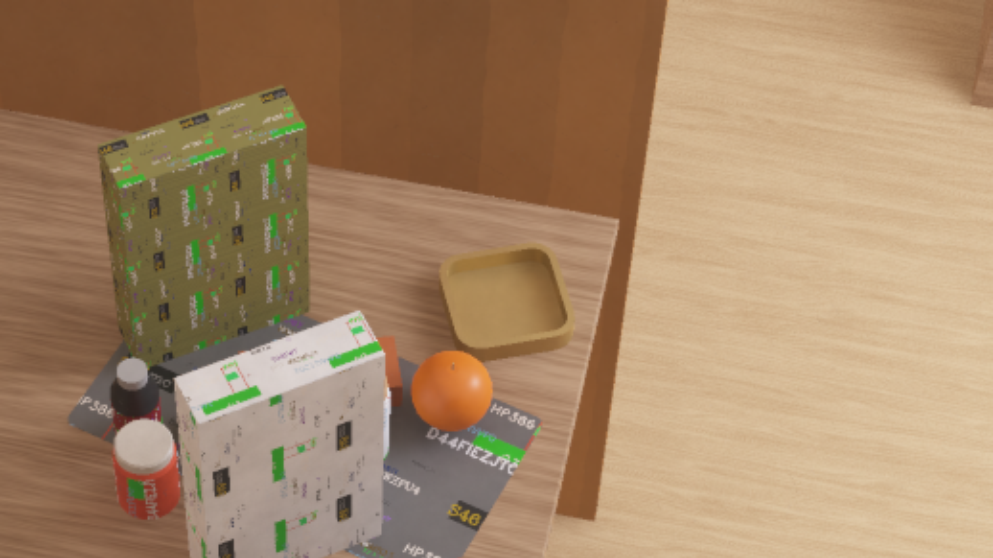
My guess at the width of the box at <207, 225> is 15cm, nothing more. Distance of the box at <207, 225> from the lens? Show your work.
Physical size ≈ 20.5 cm
Edges: (111, 259), (308, 195)
Size in the image = √((308 - 111)² + (259 - 195)²) = 207 px
Focal length ≈ 2720 px
Depth = focal length · physical size / size in the image = 2720 · 20.5 / 207 = 269.4 cm
